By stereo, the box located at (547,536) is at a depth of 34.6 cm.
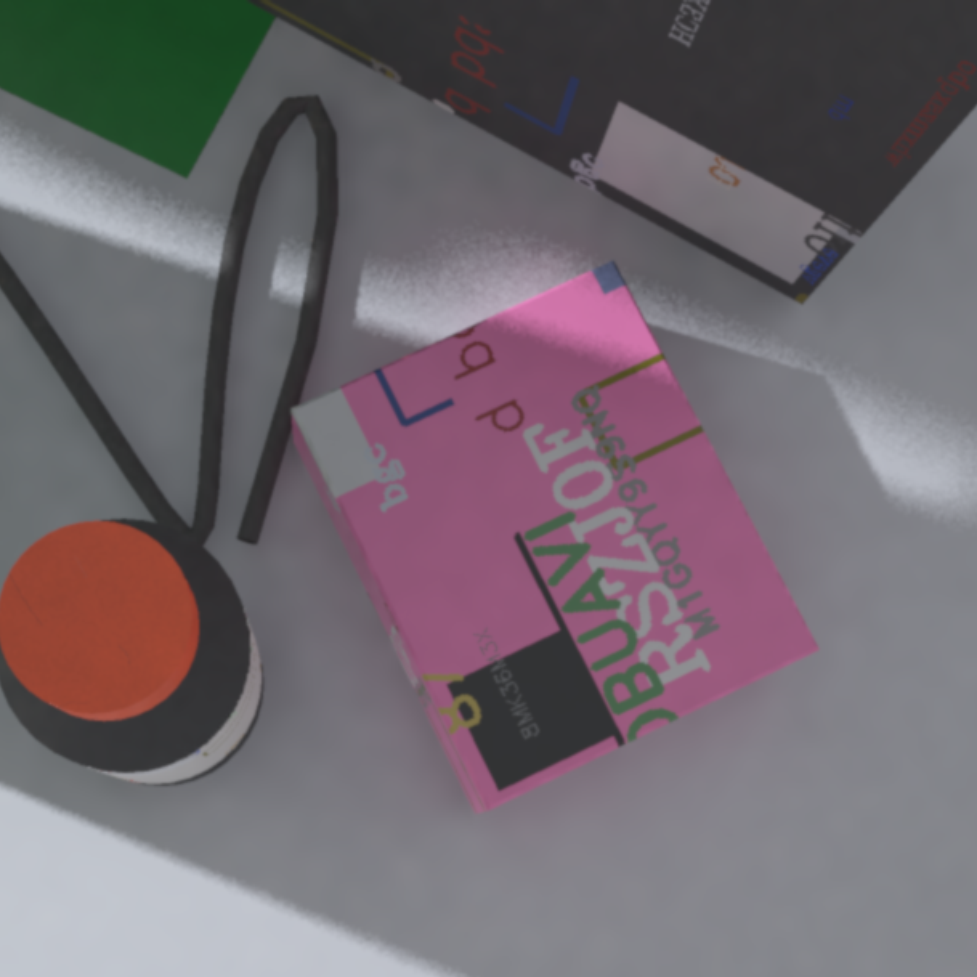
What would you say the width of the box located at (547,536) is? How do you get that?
Depth = 34.6 cm (given)
Edge pixels: (379, 615), (714, 451)
Size in pixels = sqrt((714 - 379)**2 + (615 - 451)**2) = 373 px
Focal length ~ 1530 px
Actual size = depth * size in pixels / focal length = 34.6 * 373 / 1530 = 8.4 cm
